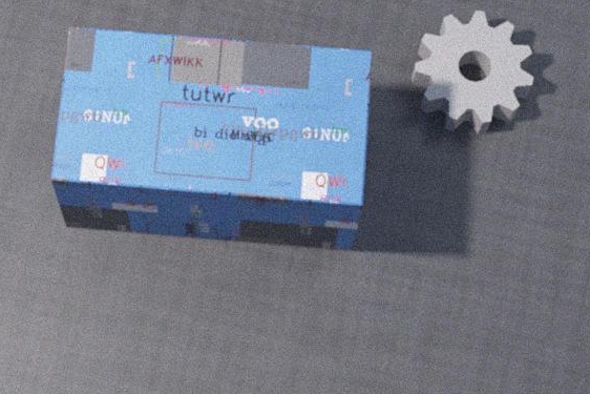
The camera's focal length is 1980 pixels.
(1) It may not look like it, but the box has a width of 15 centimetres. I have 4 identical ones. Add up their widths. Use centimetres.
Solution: 60 centimetres.
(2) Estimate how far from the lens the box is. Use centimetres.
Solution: 96.3 centimetres.
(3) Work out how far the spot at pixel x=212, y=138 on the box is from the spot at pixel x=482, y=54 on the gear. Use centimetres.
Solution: 17.4 centimetres.
